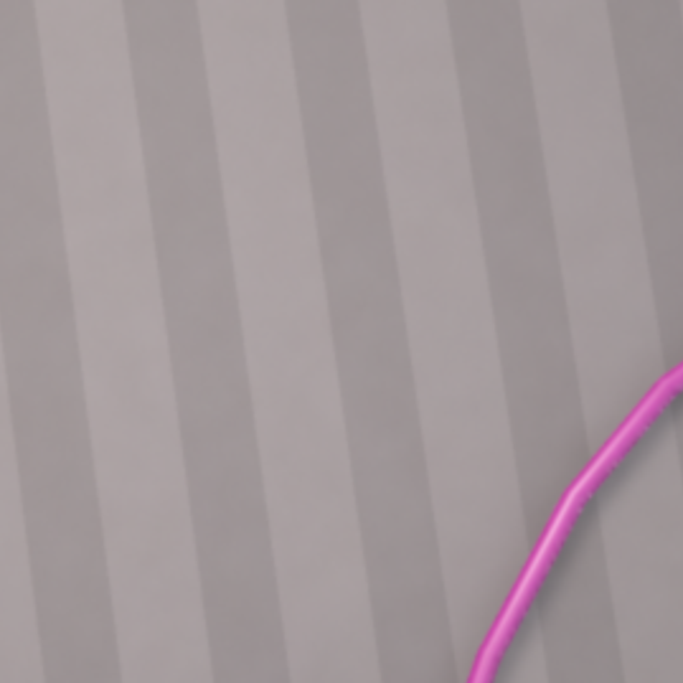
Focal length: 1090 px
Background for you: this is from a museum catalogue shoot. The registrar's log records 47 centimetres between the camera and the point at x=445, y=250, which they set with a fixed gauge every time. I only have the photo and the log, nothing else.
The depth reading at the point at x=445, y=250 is 47 centimetres.
